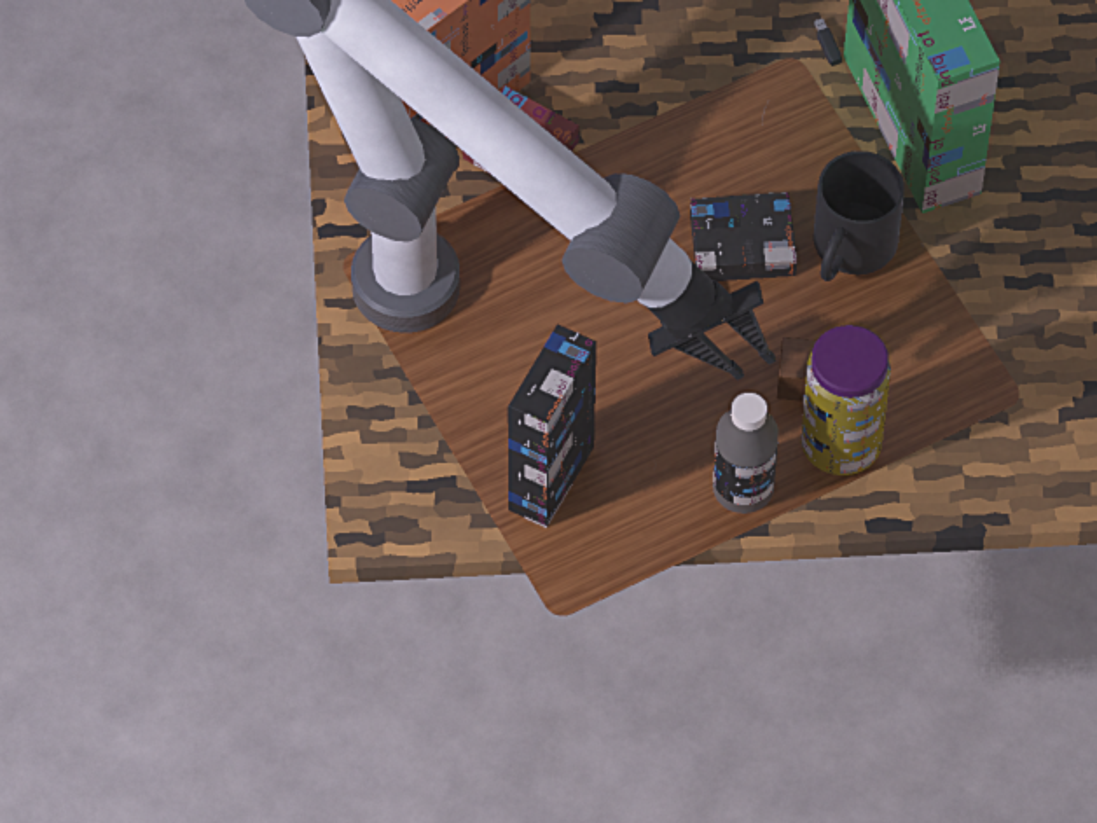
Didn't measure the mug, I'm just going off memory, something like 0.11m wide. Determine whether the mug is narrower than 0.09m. yep
